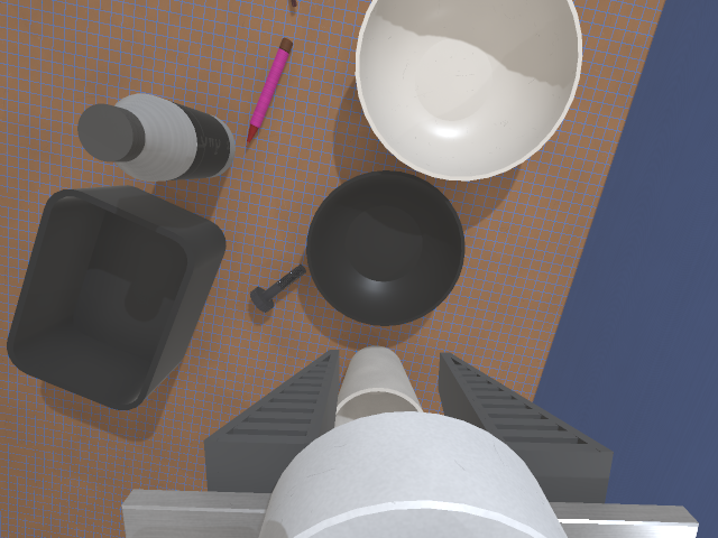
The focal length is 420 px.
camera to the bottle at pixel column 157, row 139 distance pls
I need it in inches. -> 9.8
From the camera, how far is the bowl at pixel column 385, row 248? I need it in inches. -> 14.9
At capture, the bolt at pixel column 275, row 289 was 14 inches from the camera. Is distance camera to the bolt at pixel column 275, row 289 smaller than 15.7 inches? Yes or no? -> yes
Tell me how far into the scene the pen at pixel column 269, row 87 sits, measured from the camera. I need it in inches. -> 12.8
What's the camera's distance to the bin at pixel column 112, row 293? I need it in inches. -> 14.7
